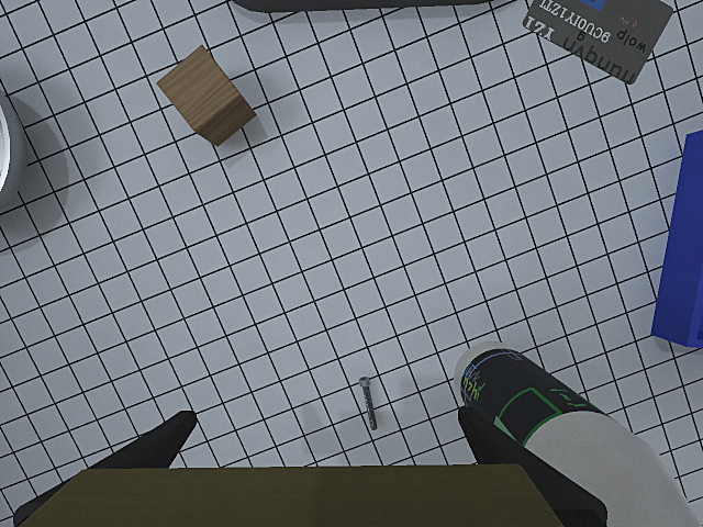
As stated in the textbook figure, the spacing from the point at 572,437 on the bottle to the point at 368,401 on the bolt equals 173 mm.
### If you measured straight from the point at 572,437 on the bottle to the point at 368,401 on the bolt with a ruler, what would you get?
173 mm

